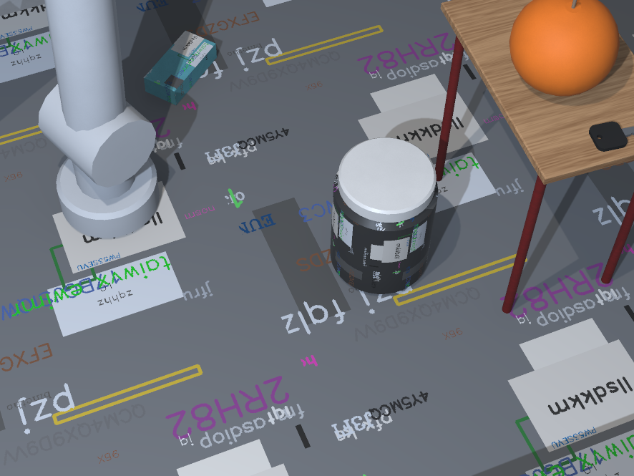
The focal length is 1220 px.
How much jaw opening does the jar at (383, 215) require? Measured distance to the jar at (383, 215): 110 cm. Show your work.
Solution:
Distance ≈ 110.0 cm, as given
Opposite edges: (332, 210), (433, 220)
Span in the image = √((433 - 332)² + (220 - 210)²) = 101 px
True span = distance × span in the image / focal length = 110.0 × 101 / 1220 = 9.1 cm
